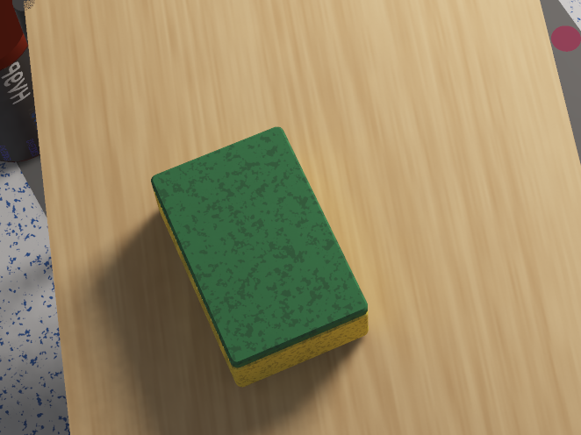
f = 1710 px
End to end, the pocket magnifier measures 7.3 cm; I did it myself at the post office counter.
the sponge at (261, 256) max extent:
10.3 cm.
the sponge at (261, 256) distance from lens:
74.6 cm.
